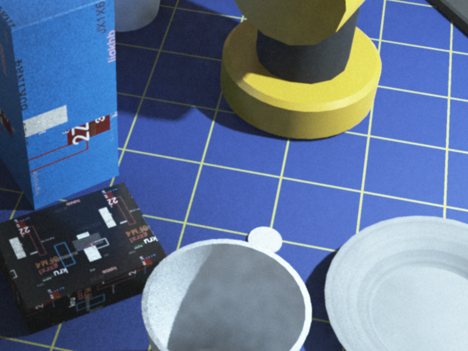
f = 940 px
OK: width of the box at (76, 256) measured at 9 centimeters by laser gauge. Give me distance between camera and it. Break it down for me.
Physical size ≈ 9.0 cm (as stated)
Edge pixels: (6, 281), (150, 228)
Apparent size = √((150 − 6)² + (281 − 228)²) = 153 px
Depth = focal length × physical size / apparent size = 940 × 9.0 / 153 = 55.3 cm
